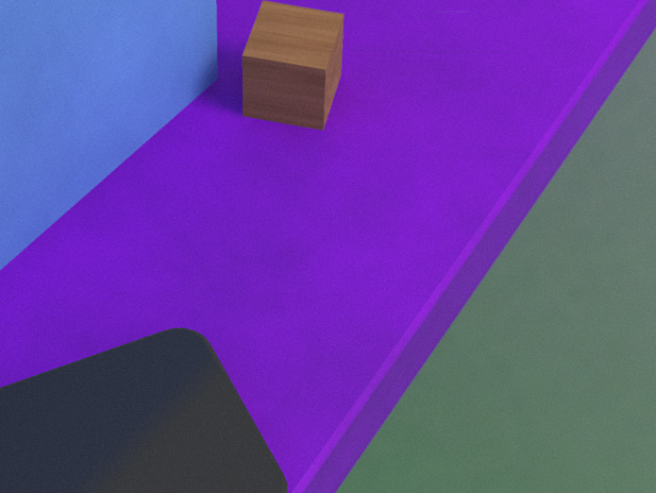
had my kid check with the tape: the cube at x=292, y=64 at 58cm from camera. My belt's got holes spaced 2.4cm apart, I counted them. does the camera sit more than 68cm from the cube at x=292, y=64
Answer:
no
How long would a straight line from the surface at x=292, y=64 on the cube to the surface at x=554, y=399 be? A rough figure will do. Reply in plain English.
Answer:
I get 61cm.
